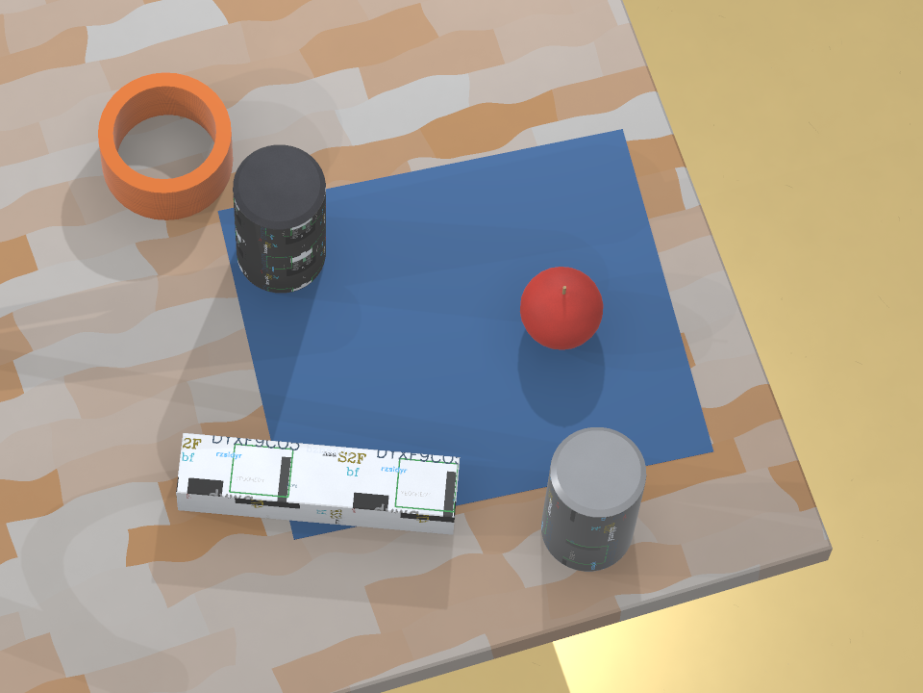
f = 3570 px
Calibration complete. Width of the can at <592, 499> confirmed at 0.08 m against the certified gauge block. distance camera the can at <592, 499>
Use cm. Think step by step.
Physical size = 8.0 cm (given)
Endpoints: (546, 491), (639, 507)
Size in pixels = sqrt((639 - 546)^2 + (507 - 491)^2) = 94 px
Depth = focal length * physical size / size in pixels = 3570 * 8.0 / 94 = 303.8 cm
